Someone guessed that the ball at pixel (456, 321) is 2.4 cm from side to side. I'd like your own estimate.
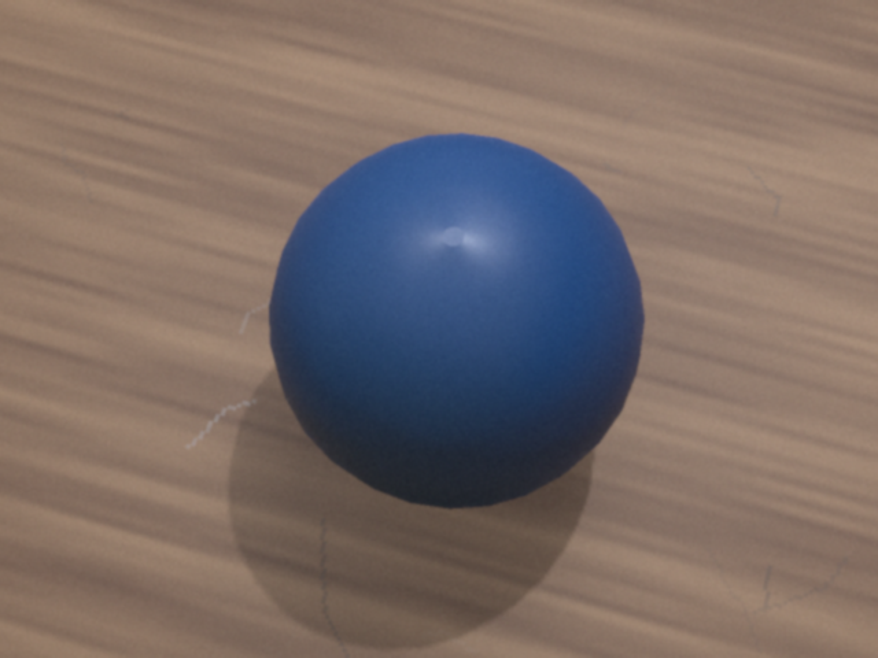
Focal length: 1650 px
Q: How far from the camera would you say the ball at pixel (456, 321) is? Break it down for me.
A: Physical size ~ 5.4 cm
Edge pixels: (282, 255), (630, 386)
Apparent size = sqrt((630 - 282)**2 + (386 - 255)**2) = 372 px
Depth = focal length * physical size / apparent size = 1650 * 5.4 / 372 = 24.0 cm
